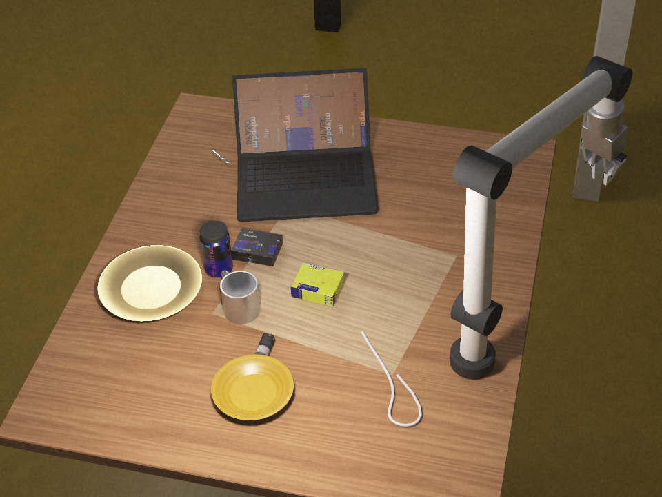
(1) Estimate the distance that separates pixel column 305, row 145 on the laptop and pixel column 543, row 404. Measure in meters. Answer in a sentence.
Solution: The straight-line distance between pixel column 305, row 145 on the laptop and pixel column 543, row 404 is 1.16 metres.
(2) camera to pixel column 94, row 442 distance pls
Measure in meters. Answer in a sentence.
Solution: Measured from the camera, pixel column 94, row 442 is 2.08 metres away.
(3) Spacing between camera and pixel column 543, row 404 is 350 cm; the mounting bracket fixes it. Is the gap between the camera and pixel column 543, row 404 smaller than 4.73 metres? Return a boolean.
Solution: True
